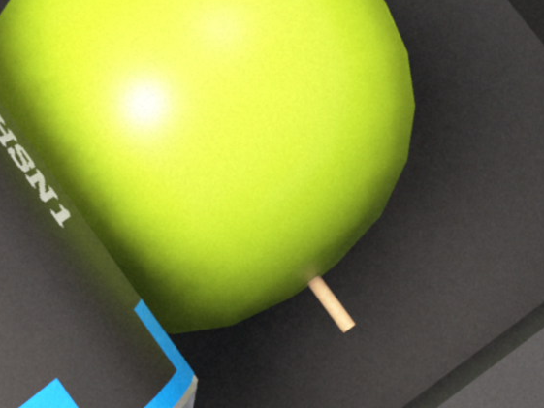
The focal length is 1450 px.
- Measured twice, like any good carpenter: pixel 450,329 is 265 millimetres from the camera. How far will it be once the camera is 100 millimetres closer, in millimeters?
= 165
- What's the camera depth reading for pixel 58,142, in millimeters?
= 203
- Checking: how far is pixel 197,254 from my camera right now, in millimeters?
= 206
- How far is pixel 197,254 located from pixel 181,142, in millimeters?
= 17
